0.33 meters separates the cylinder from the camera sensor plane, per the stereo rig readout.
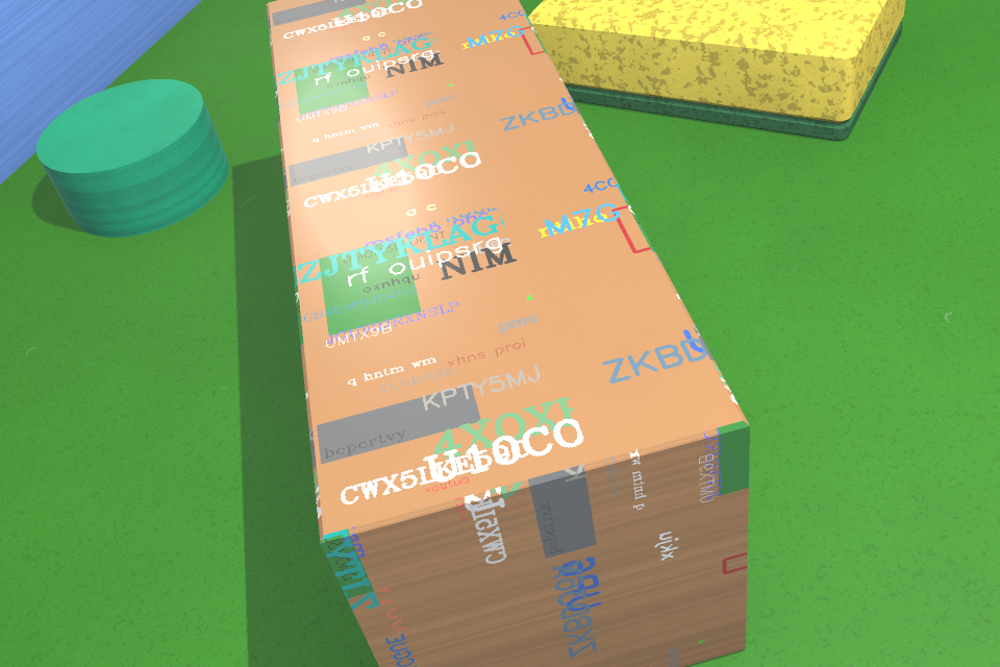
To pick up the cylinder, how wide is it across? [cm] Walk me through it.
Distance from the camera = 33.0 cm (from the question)
Endpoints: (56, 190), (213, 126)
Size in pixels = √((213 − 56)² + (190 − 126)²) = 170 px
Focal length ≈ 1010 px
Actual size = distance from the camera × size in pixels ÷ focal length = 33.0 × 170 ÷ 1010 = 5.6 cm
